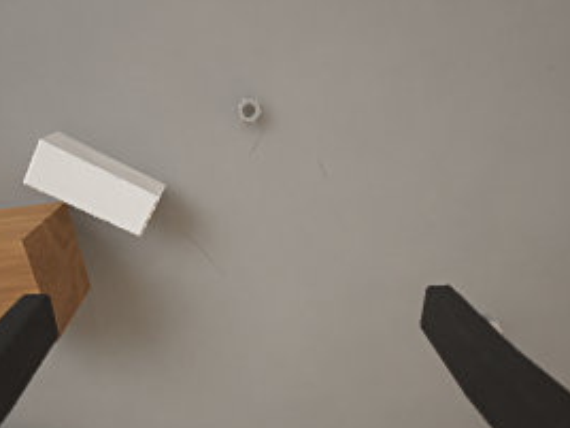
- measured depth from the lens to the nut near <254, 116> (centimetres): 20.2
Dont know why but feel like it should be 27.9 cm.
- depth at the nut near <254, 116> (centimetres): 20.2
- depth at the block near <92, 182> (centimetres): 18.5
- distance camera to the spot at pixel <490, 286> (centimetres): 25.5
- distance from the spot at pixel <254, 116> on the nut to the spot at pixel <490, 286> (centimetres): 16.9
